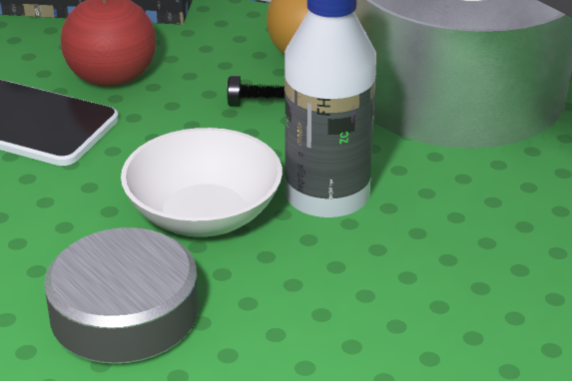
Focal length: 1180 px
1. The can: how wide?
82 mm.
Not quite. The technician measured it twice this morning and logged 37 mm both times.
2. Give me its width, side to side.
37 mm.
